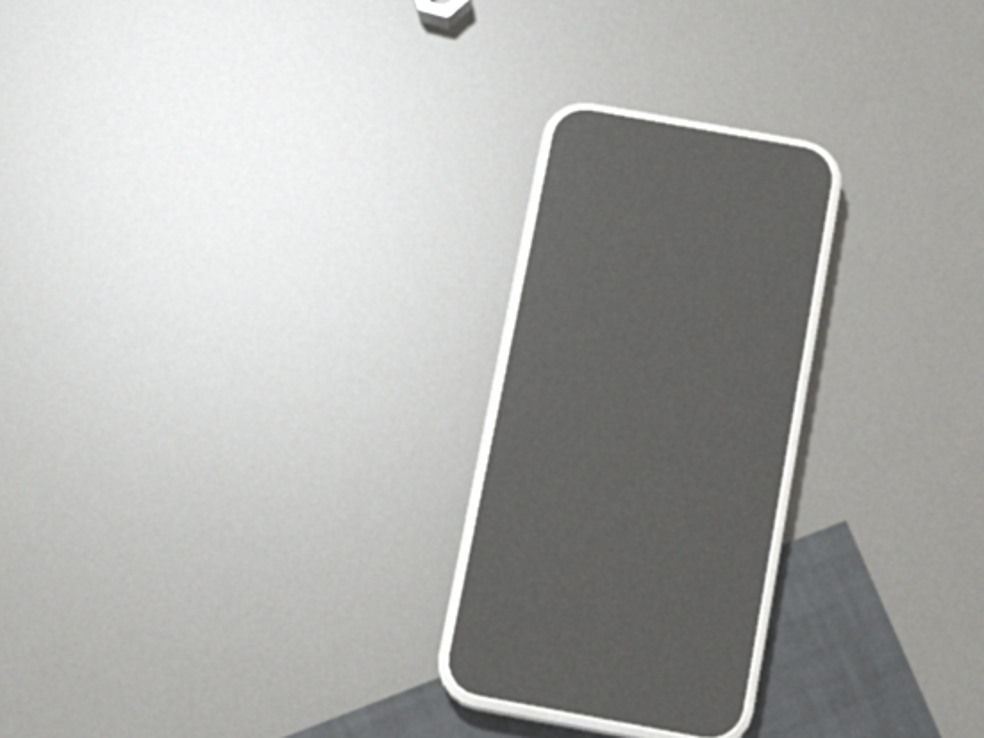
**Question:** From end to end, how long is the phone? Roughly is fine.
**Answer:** 15 cm

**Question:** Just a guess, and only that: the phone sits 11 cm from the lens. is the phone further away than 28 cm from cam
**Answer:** yes

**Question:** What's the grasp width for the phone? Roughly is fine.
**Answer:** 7 cm

